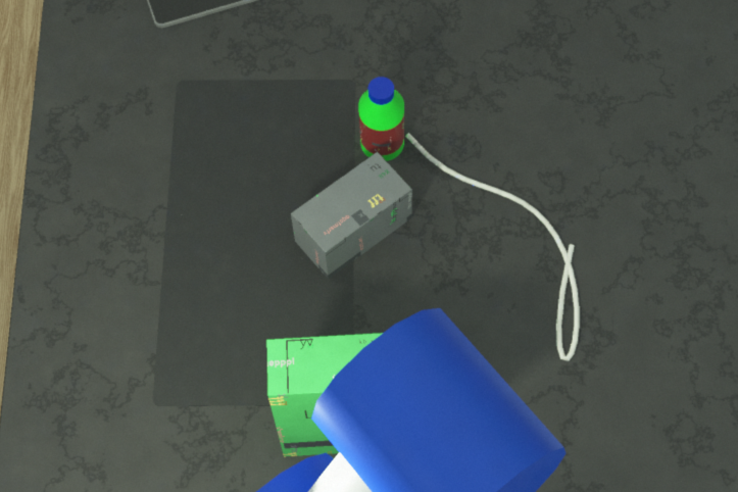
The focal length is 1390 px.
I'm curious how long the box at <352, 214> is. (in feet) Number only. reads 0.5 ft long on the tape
0.5
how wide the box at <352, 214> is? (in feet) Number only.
0.3
